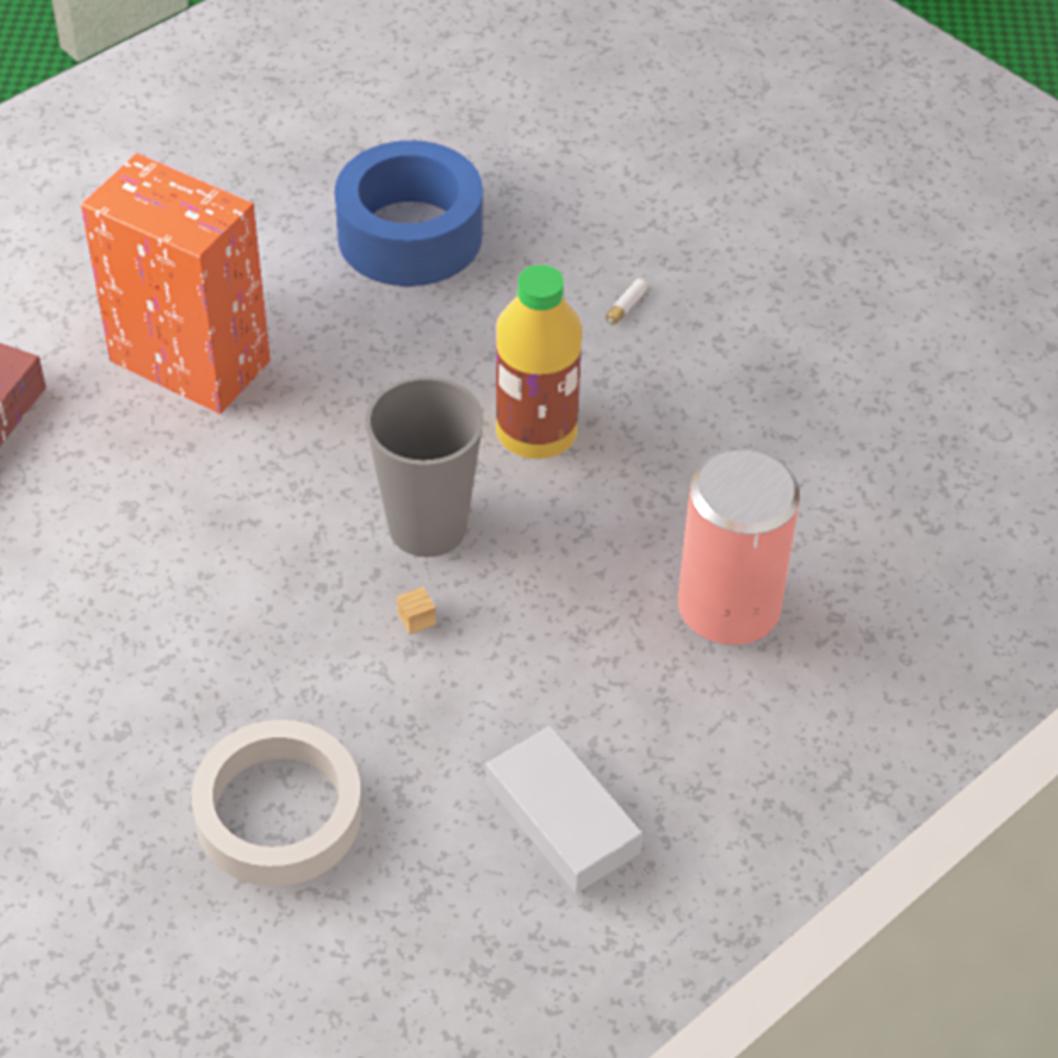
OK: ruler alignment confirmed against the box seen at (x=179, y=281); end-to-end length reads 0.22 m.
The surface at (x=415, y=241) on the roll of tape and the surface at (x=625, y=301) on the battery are 0.21 m apart.
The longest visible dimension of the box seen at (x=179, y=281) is 0.22 m.
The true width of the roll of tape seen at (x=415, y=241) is 0.14 m.
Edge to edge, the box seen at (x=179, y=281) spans 0.15 m.
